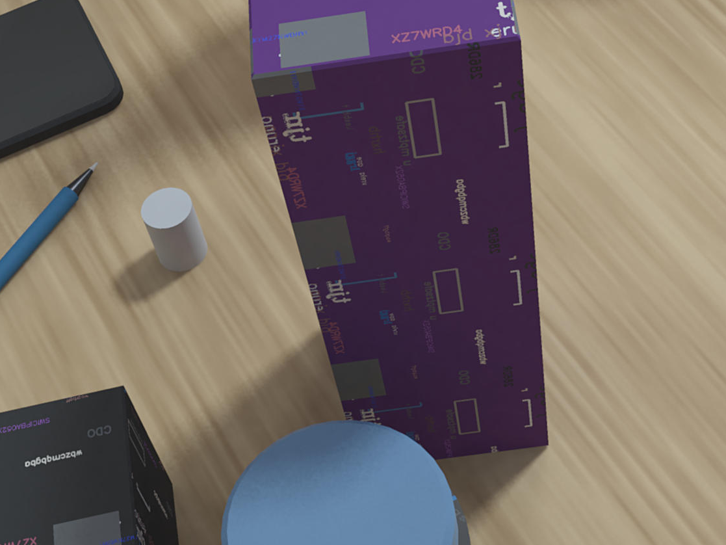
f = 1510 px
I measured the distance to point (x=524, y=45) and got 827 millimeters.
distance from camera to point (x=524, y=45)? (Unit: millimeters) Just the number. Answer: 827
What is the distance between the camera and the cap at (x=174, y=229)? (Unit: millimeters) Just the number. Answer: 739
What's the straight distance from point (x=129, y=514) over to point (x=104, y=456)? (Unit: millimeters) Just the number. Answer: 29
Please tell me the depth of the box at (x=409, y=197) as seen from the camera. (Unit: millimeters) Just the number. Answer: 531
